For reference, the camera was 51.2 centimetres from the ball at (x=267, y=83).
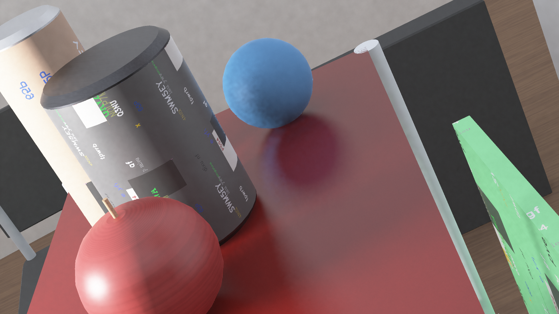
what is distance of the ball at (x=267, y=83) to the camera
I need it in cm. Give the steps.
Distance from the camera = 51.2 cm (as stated)
No estimate is needed, so the answer is 51.2 cm.
